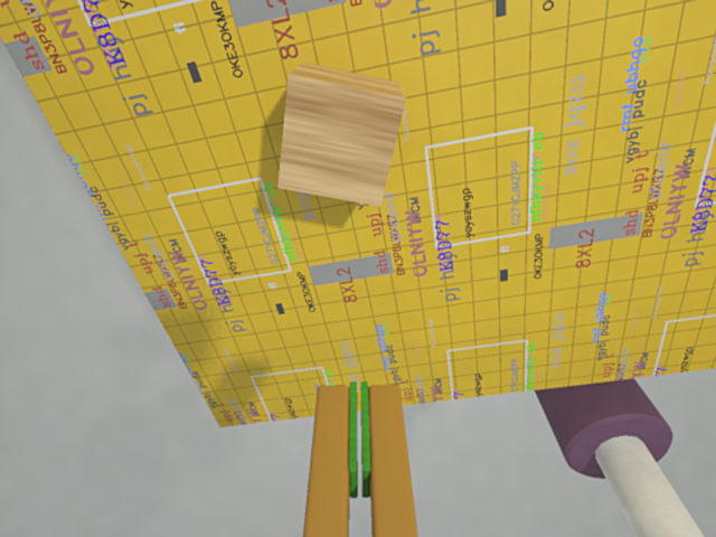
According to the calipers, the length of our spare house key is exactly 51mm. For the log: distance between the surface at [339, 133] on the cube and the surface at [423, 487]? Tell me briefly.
Somewhere around 1922mm.
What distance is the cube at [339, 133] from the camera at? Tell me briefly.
193mm.
